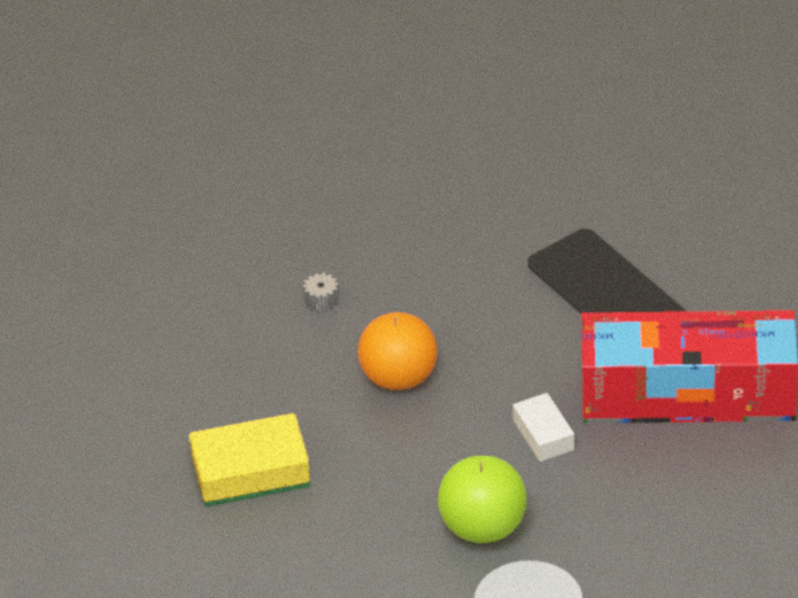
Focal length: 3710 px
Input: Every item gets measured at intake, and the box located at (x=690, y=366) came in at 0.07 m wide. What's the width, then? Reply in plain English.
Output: Edge to edge, the box located at (x=690, y=366) spans 0.07 m.
